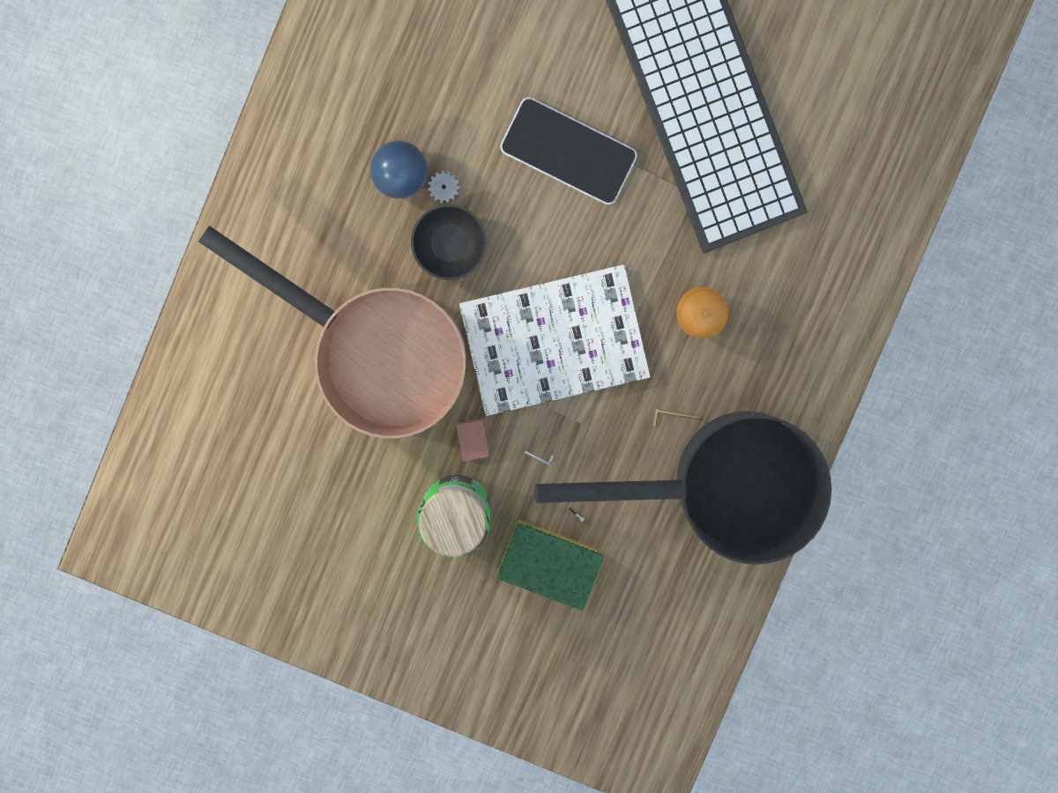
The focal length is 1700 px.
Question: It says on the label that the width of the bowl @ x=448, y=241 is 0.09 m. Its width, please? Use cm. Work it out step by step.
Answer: True span = 9.0 cm, as given
Answer: 9.0 cm
